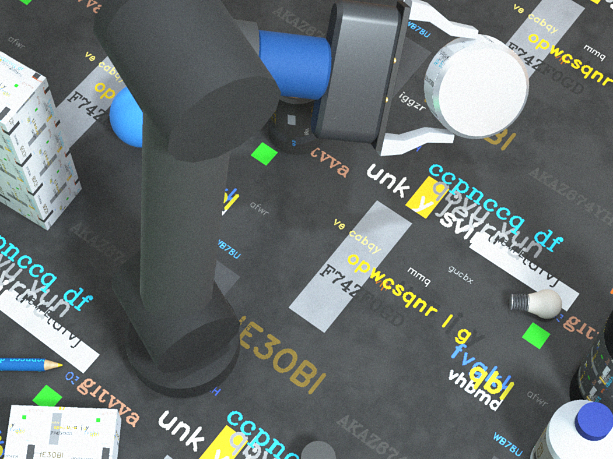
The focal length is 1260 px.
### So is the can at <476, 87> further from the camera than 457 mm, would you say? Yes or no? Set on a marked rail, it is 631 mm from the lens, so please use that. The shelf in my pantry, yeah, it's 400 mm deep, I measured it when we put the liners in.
yes

